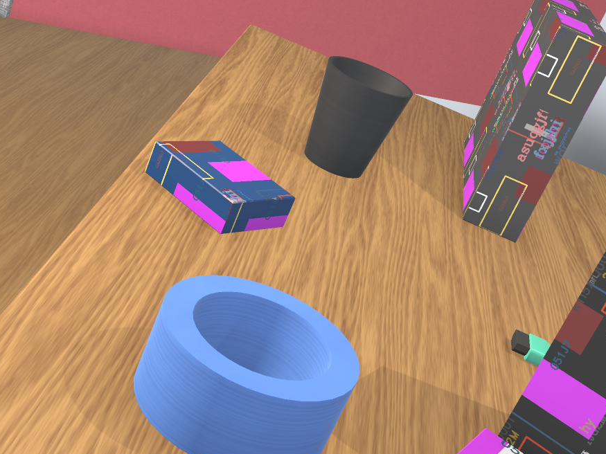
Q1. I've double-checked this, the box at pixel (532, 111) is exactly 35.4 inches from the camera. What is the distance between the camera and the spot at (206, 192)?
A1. approximately 28.5 inches

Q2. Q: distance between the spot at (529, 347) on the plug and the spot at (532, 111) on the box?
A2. approximately 10.2 inches

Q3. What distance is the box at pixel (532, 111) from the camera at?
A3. 35.4 inches

